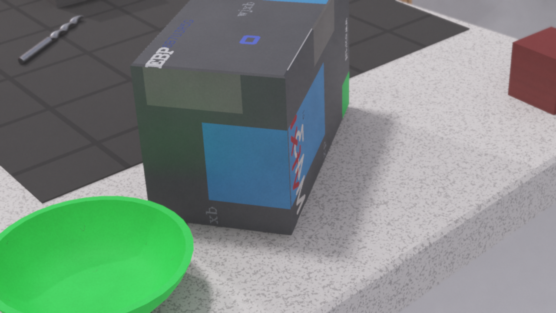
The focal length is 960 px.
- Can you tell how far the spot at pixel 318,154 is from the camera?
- 43.8 cm or so.
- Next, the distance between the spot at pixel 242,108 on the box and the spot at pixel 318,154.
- It comes to 7.1 cm.
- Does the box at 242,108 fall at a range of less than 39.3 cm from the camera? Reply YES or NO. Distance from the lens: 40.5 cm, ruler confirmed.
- NO.
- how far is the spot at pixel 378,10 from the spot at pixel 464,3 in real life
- 213.9 cm
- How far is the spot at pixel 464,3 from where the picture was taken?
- That's 271.9 cm.
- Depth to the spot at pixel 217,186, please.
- It's 42.9 cm away.
